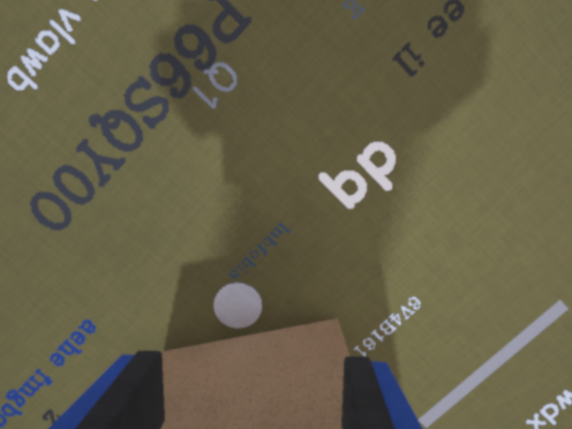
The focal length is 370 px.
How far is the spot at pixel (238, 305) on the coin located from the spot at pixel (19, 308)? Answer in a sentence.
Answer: They're about 10.6 cm apart.
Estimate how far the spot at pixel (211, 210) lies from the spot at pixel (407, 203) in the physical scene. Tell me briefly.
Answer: Somewhere around 9.1 cm.
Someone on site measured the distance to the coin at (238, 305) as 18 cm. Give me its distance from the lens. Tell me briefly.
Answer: 18 cm.
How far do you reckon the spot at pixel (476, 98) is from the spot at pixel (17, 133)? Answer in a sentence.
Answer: I get 20.4 cm.
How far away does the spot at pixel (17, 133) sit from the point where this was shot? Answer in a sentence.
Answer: That's 16.5 cm.
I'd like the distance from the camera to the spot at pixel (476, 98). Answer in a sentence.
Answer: The camera is 16.5 cm from the spot at pixel (476, 98).
